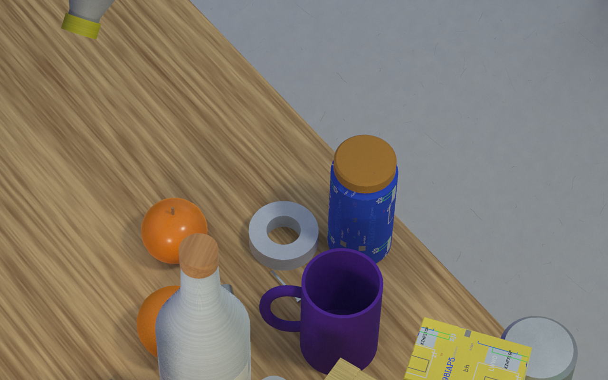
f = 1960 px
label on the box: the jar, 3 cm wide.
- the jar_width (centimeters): 3
